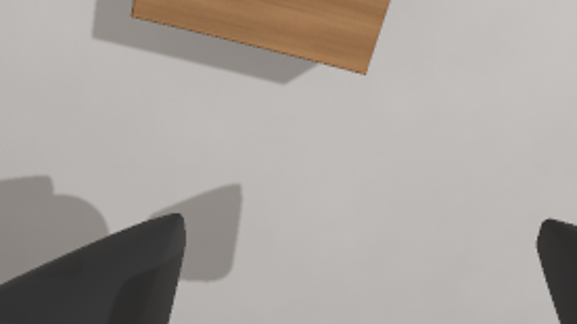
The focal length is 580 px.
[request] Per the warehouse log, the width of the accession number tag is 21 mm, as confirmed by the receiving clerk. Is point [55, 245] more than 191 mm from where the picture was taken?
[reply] Yes.
